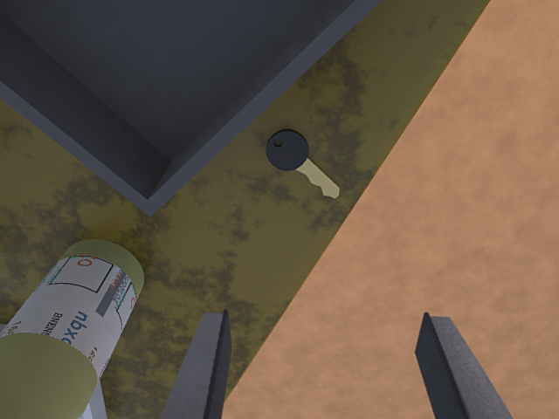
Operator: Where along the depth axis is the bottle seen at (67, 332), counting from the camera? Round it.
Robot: 0.18 m.
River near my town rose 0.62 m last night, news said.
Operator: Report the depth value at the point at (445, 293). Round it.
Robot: 1.09 m.
